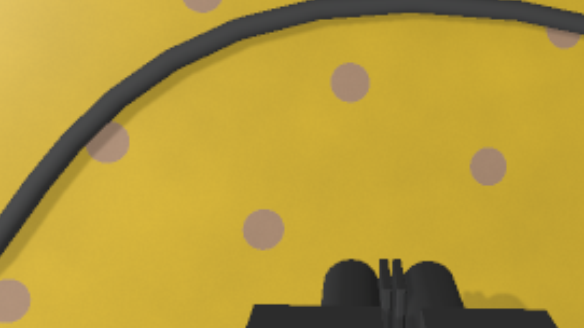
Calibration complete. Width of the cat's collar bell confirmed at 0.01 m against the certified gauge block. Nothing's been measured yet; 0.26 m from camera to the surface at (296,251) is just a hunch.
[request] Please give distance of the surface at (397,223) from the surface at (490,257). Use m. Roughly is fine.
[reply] 0.03
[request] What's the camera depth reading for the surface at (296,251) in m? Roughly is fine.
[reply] 0.2
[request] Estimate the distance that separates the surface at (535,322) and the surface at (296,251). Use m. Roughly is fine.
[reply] 0.1
